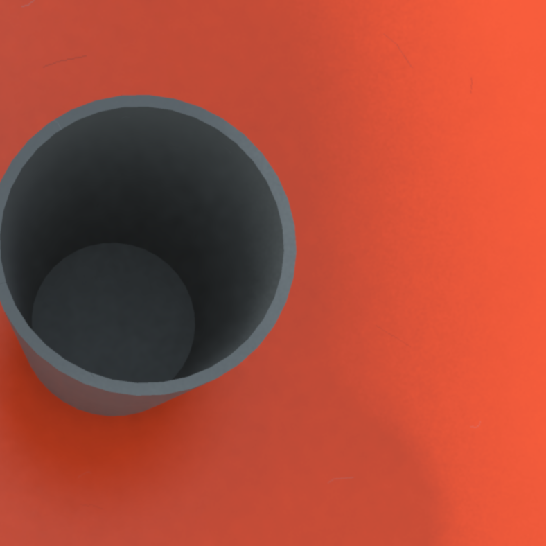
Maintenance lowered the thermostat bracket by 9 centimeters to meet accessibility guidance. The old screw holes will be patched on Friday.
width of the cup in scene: 7 centimeters
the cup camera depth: 61 centimeters
